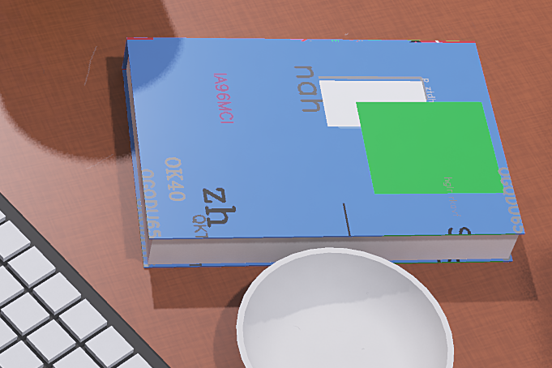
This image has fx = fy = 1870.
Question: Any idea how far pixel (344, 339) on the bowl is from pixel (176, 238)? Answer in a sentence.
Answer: The Euclidean distance from pixel (344, 339) on the bowl to pixel (176, 238) measures 0.095 metres.

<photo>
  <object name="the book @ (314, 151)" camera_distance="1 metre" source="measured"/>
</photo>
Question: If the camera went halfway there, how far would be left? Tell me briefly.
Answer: That would be 0.5 metres.

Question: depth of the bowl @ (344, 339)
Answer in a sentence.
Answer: In camera coordinates, the bowl @ (344, 339) has a depth of 0.955 metres.

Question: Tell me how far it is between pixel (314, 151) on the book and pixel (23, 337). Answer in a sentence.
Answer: The direct distance between pixel (314, 151) on the book and pixel (23, 337) works out to 0.192 metres.

